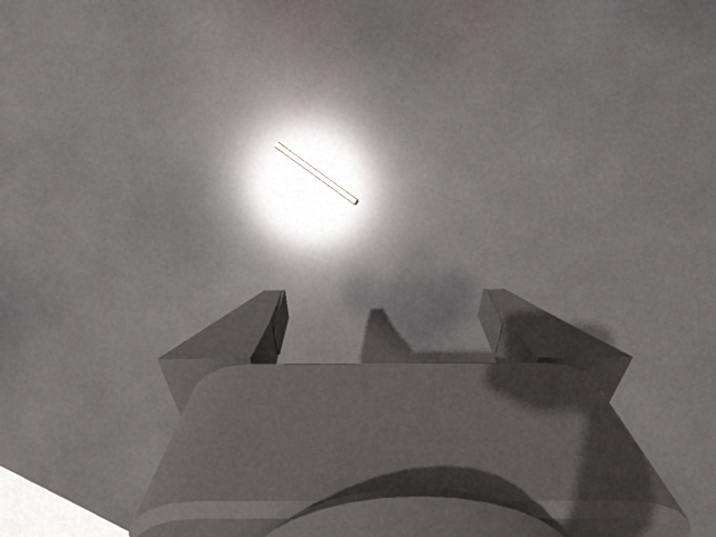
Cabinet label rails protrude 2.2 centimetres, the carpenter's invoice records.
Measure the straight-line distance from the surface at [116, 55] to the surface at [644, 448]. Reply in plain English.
Just about 49.6 centimetres.
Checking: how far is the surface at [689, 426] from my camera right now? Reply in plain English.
About 25.5 centimetres.
